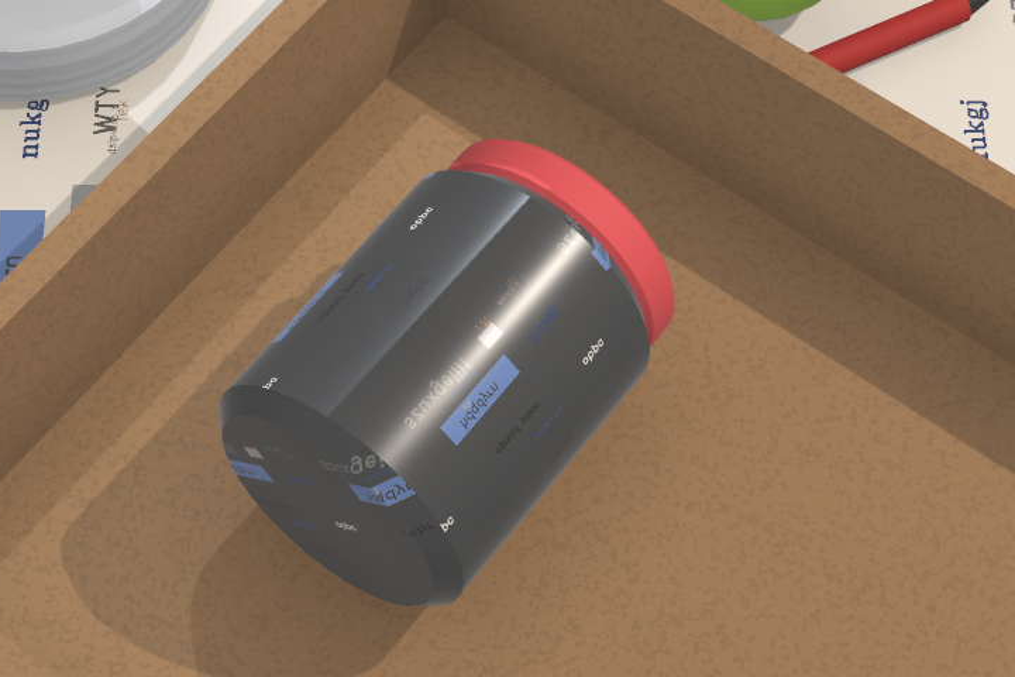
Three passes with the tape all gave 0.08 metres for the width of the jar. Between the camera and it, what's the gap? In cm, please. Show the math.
True span = 8.0 cm (from the question)
Endpoints: (339, 269), (566, 464)
Apparent span = sqrt((566 - 339)**2 + (464 - 269)**2) = 299 px
Focal length ~ 2480 px
Distance = focal length * true span / apparent span = 2480 * 8.0 / 299 = 66.4 cm
